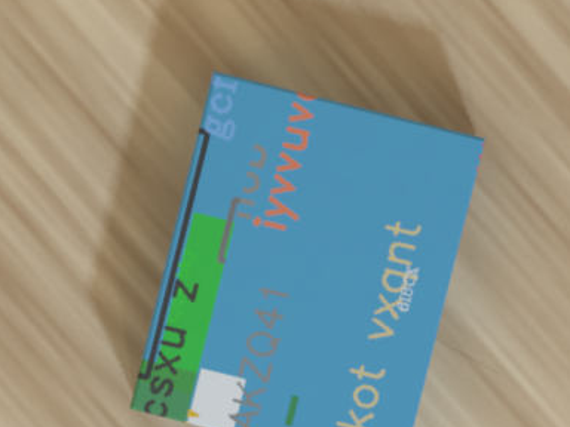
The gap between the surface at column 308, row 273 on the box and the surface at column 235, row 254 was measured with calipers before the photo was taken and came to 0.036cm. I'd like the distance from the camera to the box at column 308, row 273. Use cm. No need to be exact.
64cm
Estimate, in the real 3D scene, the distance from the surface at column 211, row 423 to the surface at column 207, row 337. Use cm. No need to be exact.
2cm
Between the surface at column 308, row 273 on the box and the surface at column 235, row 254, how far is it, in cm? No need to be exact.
It looks closer to 2cm, so I'd double-check that 0.036cm.
